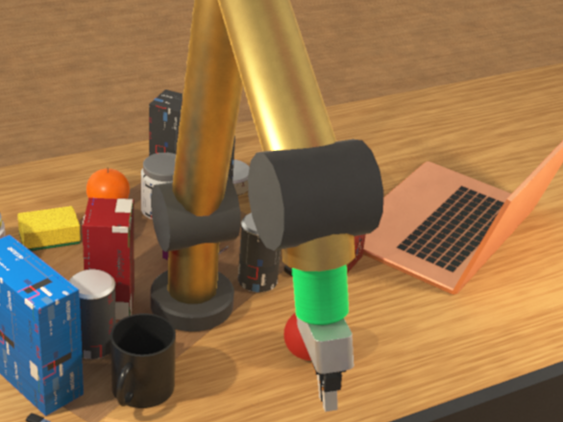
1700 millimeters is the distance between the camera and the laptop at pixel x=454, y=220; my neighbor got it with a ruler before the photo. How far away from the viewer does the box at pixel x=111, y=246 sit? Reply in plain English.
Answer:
That's 1371 millimeters.
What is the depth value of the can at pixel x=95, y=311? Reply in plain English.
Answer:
The camera is 1325 millimeters from the can at pixel x=95, y=311.
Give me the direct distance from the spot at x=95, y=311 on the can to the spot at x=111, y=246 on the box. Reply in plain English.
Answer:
96 millimeters
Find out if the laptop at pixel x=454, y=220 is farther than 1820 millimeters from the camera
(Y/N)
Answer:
N
